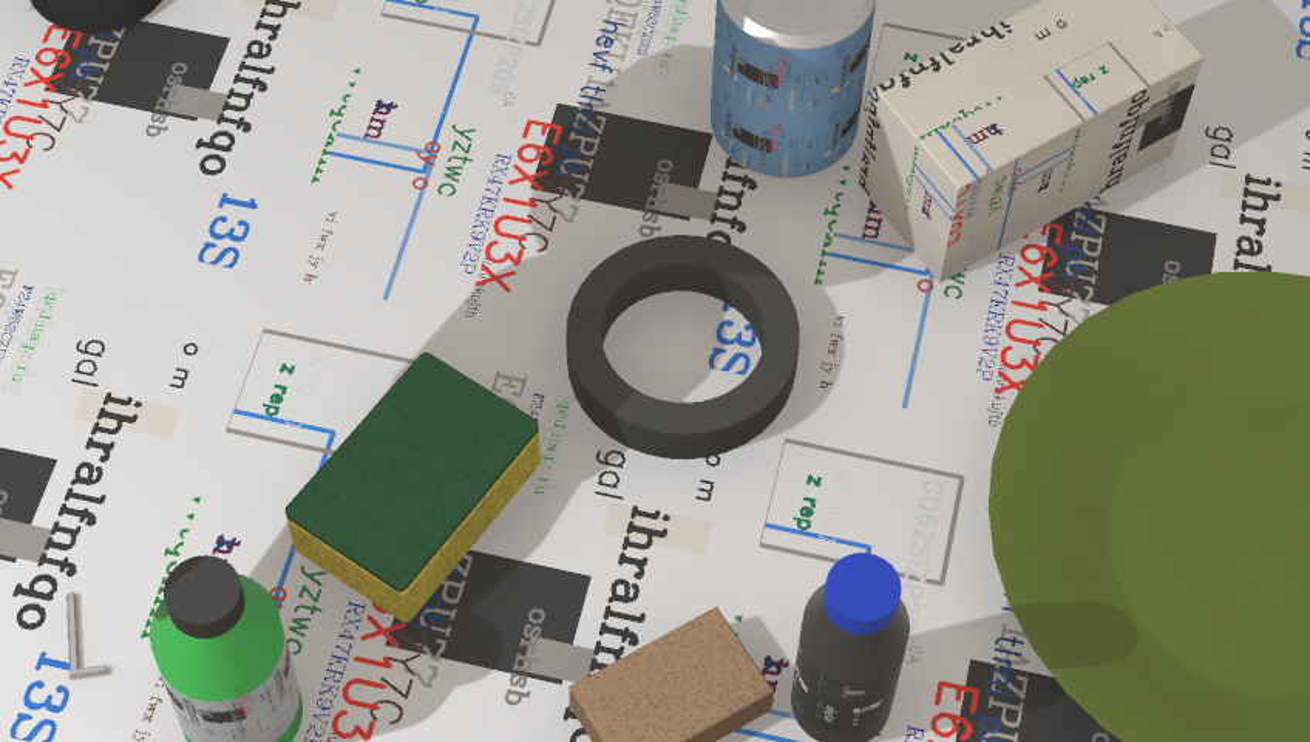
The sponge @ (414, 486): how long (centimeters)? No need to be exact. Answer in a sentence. It's about 11 centimeters long.
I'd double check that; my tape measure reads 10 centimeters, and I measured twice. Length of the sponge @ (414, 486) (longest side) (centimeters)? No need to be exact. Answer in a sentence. I'll go with the given 10 centimeters.
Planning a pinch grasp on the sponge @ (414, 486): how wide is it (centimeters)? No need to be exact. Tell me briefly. 7 centimeters wide.
